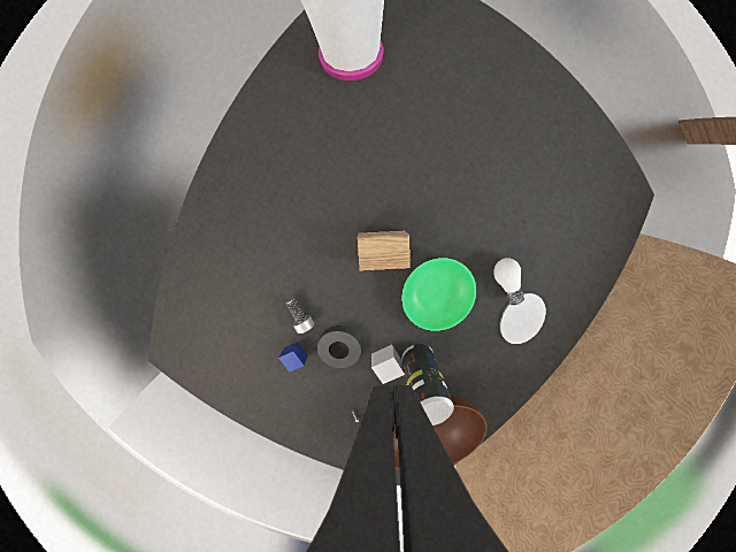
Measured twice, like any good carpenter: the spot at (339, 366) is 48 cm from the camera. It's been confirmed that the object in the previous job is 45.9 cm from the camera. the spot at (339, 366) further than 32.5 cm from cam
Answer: yes
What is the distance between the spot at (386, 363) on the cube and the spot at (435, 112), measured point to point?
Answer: Straight line: 44.5 cm.
